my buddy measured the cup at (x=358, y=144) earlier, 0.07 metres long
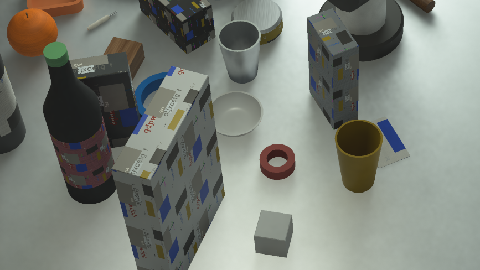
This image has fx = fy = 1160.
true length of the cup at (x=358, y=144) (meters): 0.07
